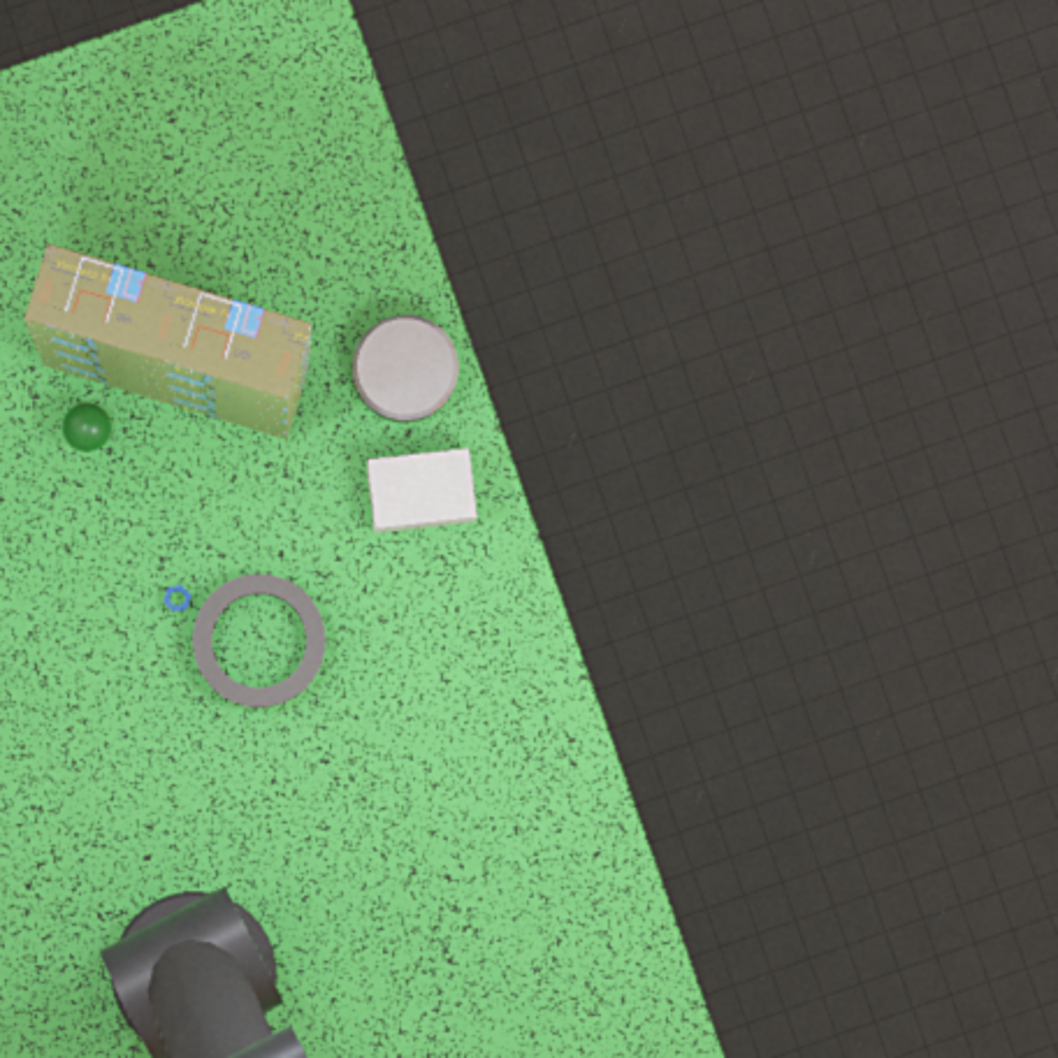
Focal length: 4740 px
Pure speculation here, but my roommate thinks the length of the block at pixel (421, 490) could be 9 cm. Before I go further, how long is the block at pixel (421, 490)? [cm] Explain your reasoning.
Distance from the camera ≈ 376.3 cm
Edges: (372, 496), (471, 485)
Size in the image = √((471 − 372)² + (496 − 485)²) = 100 px
Actual size = distance from the camera × size in the image / focal length = 376.3 × 100 / 4740 = 7.9 cm
